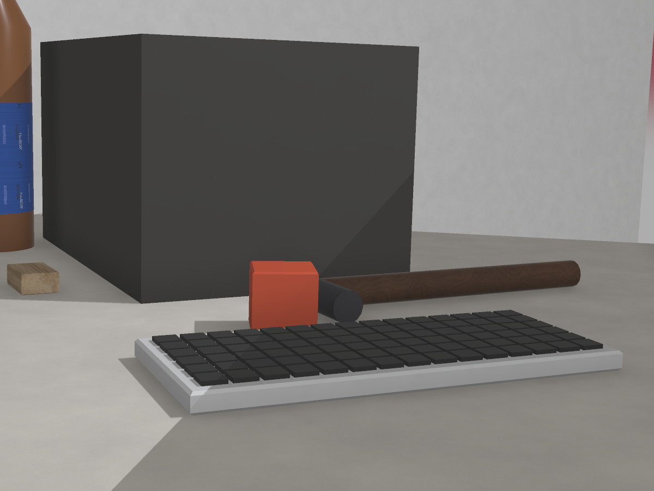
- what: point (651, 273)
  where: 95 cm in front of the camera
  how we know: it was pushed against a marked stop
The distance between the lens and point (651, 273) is 95 cm.
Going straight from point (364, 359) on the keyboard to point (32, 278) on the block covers 32 cm.
